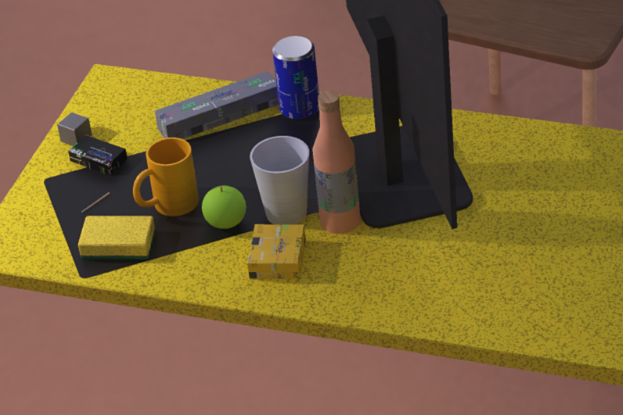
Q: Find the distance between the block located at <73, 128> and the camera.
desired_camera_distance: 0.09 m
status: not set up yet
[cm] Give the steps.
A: True span ≈ 4.8 cm
Edges: (59, 131), (89, 125)
Apparent span = √((89 − 59)² + (131 − 125)²) = 31 px
Focal length ≈ 1950 px
Distance from the camera = focal length × true span / apparent span = 1950 × 4.8 / 31 = 301.9 cm
